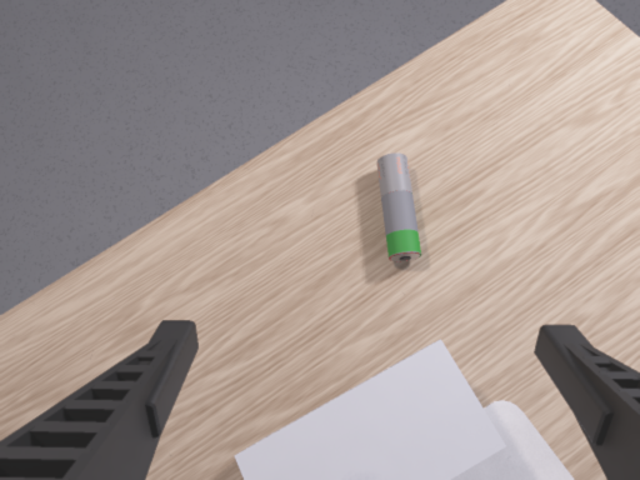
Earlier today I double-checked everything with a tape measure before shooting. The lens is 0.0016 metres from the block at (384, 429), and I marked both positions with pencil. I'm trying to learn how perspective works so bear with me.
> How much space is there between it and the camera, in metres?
About 0.208 metres, going by the photo. Is 0.0016 metres a typo?
